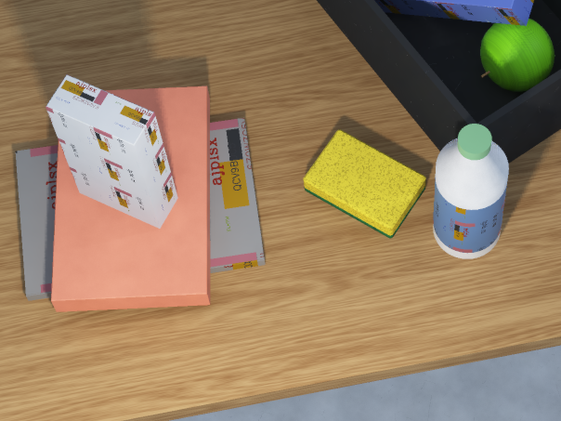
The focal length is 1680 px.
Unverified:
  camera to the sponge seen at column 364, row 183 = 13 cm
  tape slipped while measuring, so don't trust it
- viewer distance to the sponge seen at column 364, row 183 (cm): 165
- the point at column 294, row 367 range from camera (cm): 160
